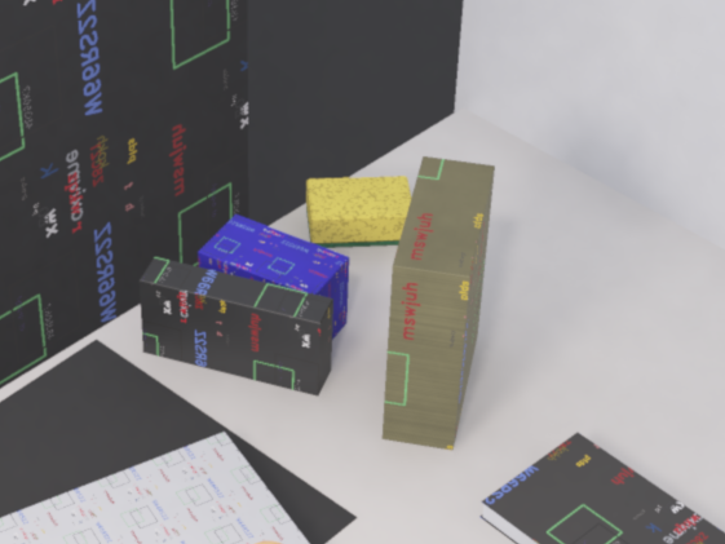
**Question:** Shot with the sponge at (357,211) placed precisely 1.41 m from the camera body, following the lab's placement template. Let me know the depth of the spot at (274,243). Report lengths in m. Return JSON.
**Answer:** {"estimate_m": 1.32}

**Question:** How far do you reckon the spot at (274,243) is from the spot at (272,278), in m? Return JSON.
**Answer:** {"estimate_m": 0.04}

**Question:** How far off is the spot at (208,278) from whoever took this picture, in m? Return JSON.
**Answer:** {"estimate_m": 1.28}

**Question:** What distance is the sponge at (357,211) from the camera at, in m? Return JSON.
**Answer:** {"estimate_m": 1.41}

